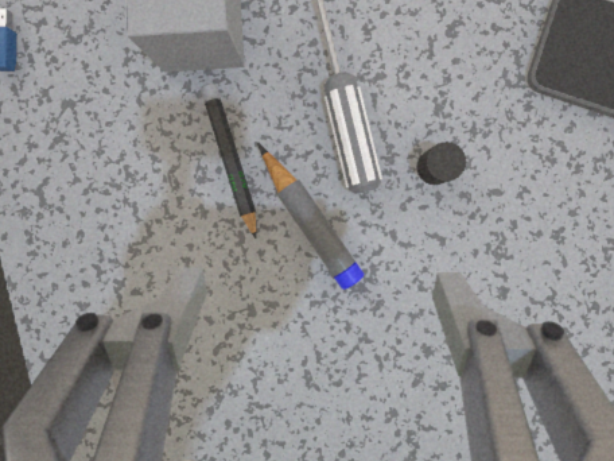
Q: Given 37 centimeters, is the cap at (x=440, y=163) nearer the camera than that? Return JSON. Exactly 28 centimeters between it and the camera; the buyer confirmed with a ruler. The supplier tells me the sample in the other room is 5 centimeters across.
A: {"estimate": true}
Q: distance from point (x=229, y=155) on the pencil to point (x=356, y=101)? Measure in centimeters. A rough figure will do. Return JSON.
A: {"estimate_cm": 10}
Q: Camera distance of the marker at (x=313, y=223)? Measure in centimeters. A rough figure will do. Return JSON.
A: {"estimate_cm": 29}
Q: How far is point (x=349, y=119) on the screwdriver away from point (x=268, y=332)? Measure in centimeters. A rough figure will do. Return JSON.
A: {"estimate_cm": 17}
